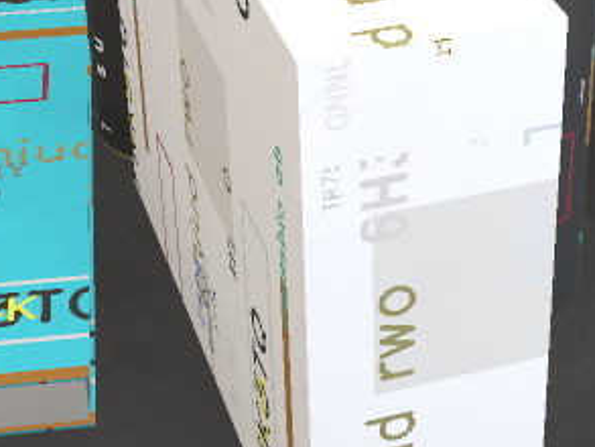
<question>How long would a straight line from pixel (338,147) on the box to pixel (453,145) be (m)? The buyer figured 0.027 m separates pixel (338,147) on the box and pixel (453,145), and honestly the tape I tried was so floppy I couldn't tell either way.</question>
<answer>0.026 m</answer>
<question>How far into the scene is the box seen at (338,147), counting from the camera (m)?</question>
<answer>0.377 m</answer>
